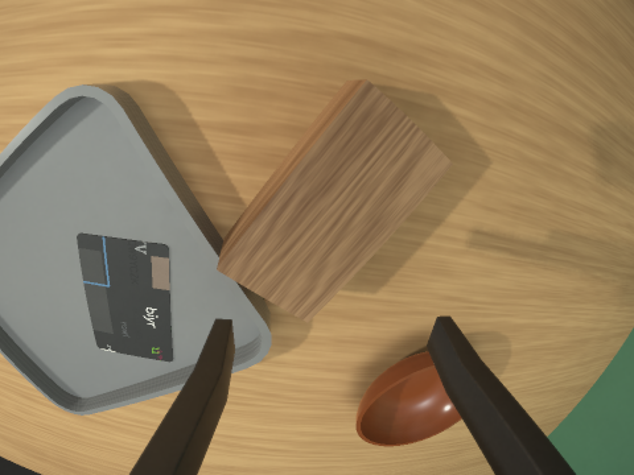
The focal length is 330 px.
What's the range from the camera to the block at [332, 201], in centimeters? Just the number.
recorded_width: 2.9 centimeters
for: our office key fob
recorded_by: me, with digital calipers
12.7

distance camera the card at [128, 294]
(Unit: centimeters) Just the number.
16.3

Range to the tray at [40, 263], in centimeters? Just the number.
14.6

